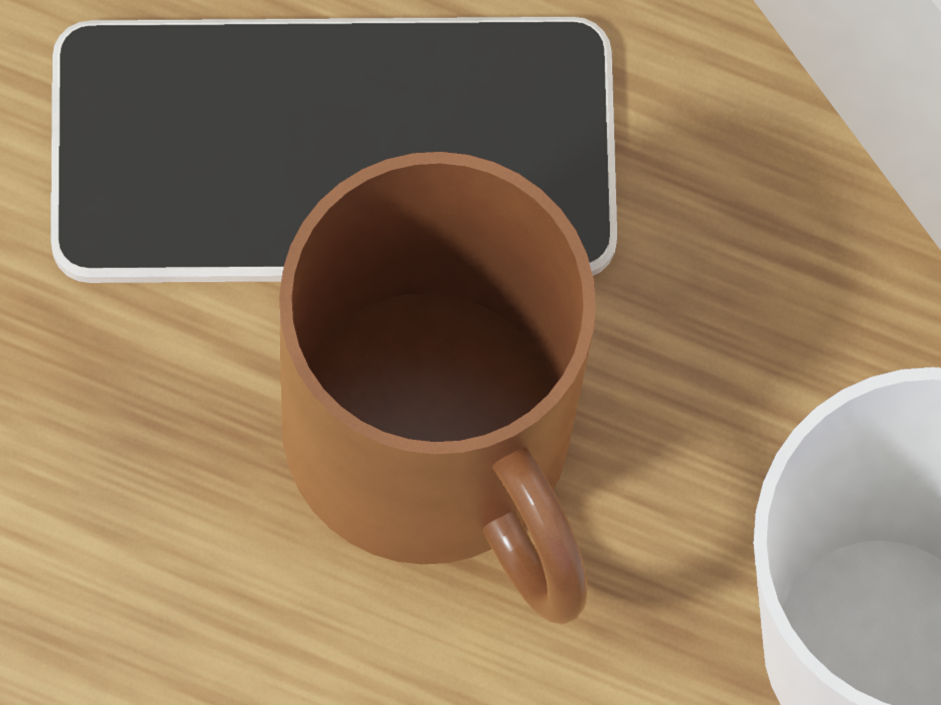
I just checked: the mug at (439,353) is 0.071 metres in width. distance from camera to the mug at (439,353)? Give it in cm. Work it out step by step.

Physical span = 7.1 cm (your figure)
Opposite edges: (281, 381), (579, 390)
Apparent span = sqrt((579 - 281)^2 + (390 - 381)^2) = 298 px
Focal length ≈ 4440 px
Distance from the camera = focal length * physical span / apparent span = 4440 * 7.1 / 298 = 105.8 cm
